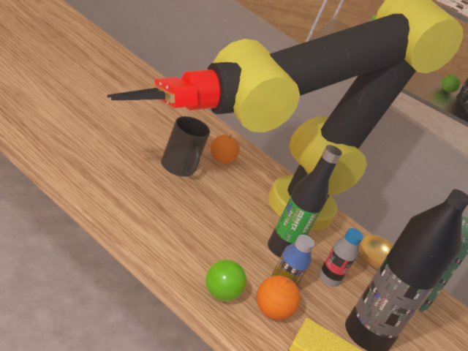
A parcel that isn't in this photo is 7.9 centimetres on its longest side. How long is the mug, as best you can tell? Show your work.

Distance ~ 139.8 cm
Edges: (175, 174), (195, 118)
Span in pixels = sqrt((195 - 175)**2 + (174 - 118)**2) = 59 px
Focal length ~ 710 px
True span = distance * span in pixels / focal length = 139.8 * 59 / 710 = 11.6 cm
